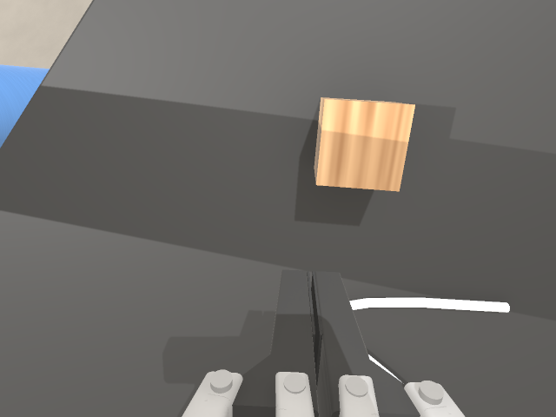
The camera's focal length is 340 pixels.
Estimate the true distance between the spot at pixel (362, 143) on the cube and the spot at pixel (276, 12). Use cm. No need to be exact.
9cm

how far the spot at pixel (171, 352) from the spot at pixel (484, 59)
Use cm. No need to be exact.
28cm

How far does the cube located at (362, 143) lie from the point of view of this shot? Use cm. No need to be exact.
16cm

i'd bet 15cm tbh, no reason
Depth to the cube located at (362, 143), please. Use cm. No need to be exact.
16cm

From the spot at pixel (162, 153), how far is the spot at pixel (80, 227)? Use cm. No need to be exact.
8cm

